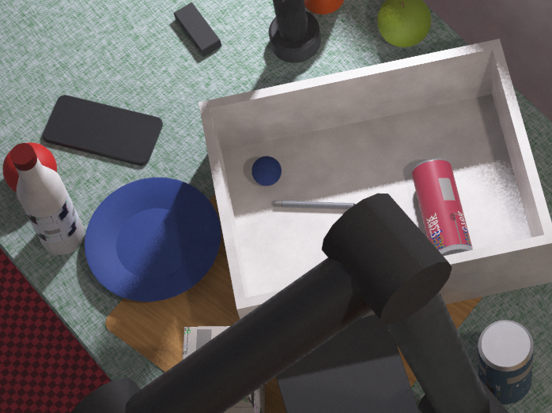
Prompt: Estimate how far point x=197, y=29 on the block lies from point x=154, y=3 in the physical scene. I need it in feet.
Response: 0.3

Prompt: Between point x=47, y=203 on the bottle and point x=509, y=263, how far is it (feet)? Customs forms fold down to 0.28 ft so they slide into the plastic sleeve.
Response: 1.9

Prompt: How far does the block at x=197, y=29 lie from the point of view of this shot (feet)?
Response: 8.1

